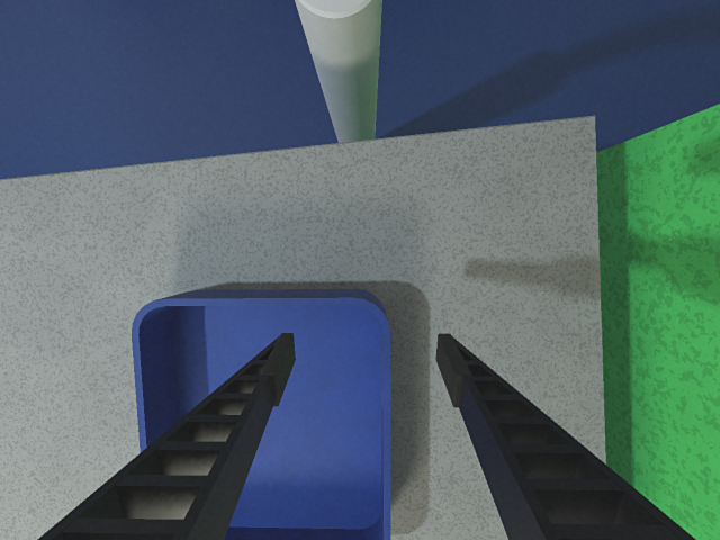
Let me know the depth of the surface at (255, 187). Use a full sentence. The depth at the surface at (255, 187) is 12.8 in.
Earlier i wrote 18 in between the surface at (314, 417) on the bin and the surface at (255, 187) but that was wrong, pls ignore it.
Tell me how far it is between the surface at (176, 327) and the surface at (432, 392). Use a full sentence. Measured point to point, the surface at (176, 327) and the surface at (432, 392) are 11.3 in apart.
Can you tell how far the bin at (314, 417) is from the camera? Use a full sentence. Relative to the camera, the bin at (314, 417) sits at a depth of 13.5 in.
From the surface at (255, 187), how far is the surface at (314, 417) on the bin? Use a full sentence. A string stretched from the surface at (314, 417) on the bin to the surface at (255, 187) would measure 10 in.
